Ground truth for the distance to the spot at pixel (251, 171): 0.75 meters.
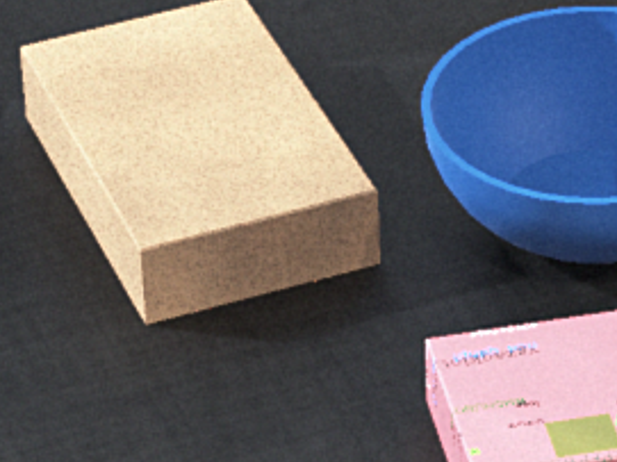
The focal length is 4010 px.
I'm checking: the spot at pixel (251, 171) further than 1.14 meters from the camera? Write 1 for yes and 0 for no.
0
